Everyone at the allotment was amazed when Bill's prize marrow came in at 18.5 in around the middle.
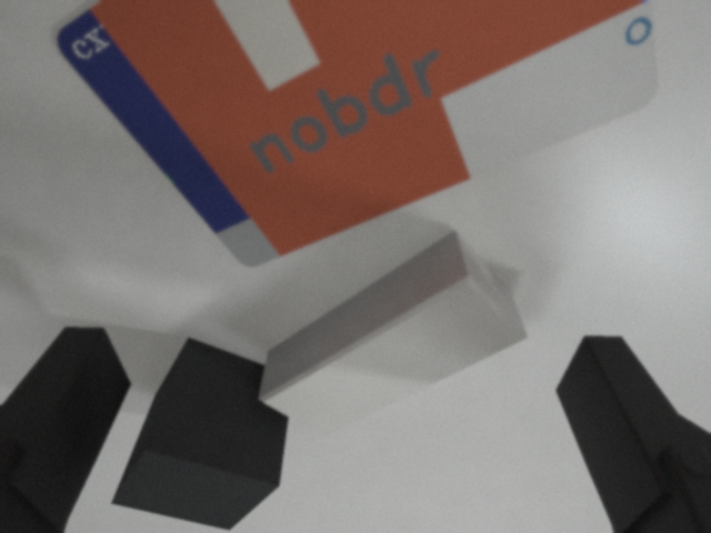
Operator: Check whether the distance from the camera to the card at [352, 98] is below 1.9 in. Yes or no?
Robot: no
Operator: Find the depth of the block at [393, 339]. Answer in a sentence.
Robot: It's about 3.7 in away.
